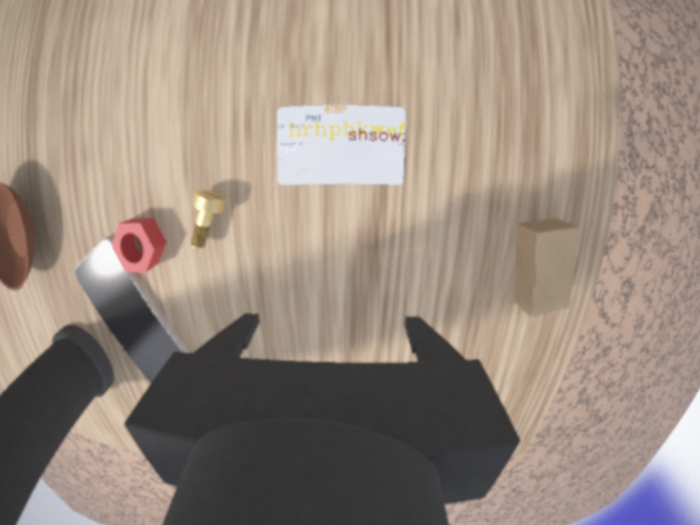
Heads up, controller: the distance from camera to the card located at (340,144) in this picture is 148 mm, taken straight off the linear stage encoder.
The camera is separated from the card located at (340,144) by 148 mm.
